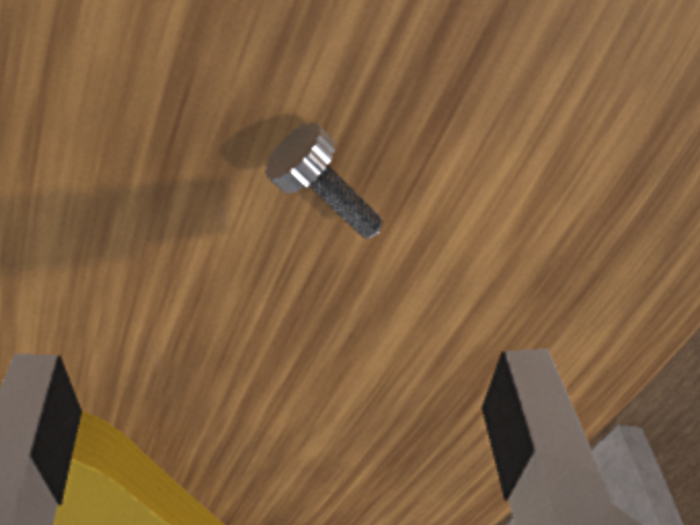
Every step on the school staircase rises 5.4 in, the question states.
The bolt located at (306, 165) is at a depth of 6 in.
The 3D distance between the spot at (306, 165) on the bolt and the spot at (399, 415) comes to 5 in.
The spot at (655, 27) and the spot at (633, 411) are 78 in apart.
